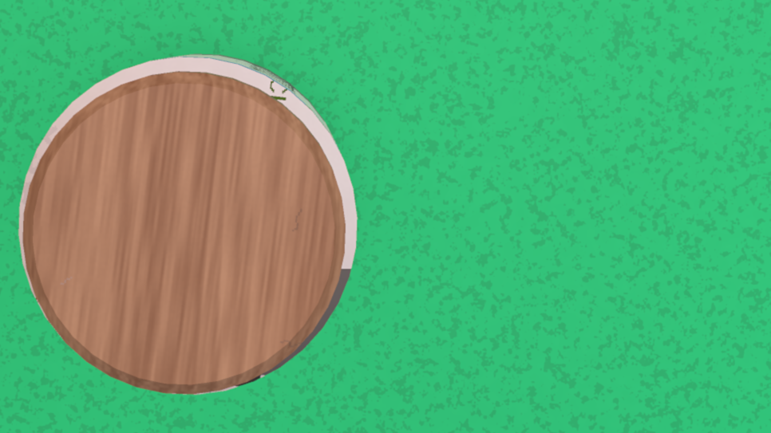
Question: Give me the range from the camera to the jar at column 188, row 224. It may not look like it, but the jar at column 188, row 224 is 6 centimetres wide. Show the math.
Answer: Physical span = 6.0 cm (given)
Edge pixels: (27, 277), (348, 174)
Span in the image = √((348 - 27)² + (277 - 174)²) = 337 px
Focal length ≈ 2630 px
Distance from the camera = focal length · physical span / span in the image = 2630 · 6.0 / 337 = 46.8 cm
